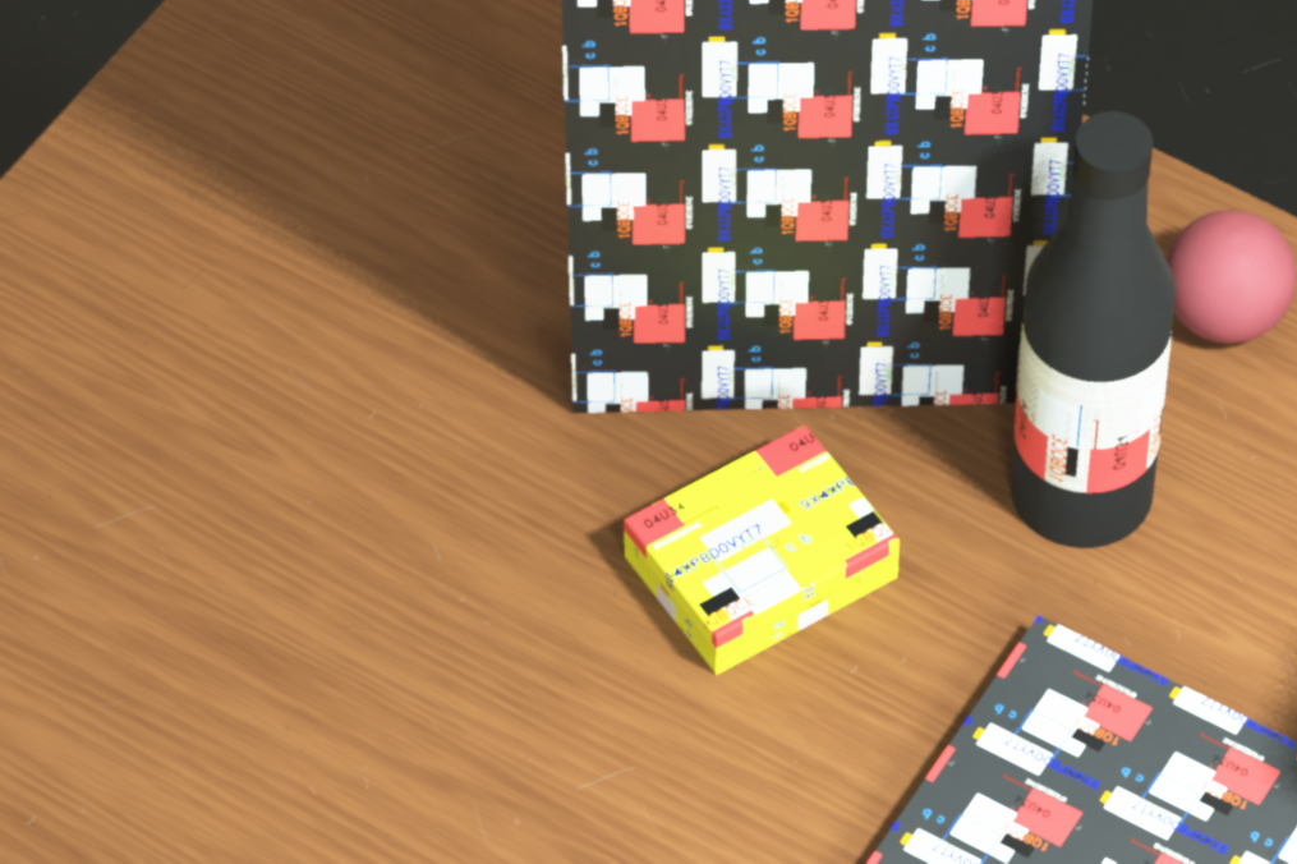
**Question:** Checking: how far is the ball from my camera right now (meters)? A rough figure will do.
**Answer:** 2.4 metres.

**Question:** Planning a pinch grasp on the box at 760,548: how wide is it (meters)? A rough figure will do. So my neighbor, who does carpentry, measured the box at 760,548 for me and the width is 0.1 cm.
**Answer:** About 0.1 metres, going by the photo. Is 0.1 cm a typo?

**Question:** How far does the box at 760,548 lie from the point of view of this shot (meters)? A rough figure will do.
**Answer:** Close to 2.3 metres.

